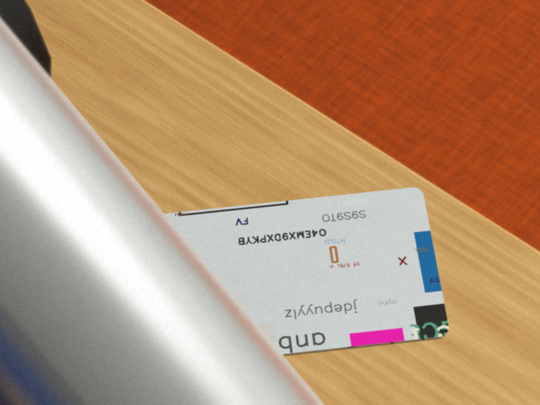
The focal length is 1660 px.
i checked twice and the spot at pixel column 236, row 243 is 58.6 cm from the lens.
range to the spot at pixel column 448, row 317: 56.6 cm
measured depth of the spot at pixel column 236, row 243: 58.6 cm
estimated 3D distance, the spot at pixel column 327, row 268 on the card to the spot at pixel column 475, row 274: 5.2 cm
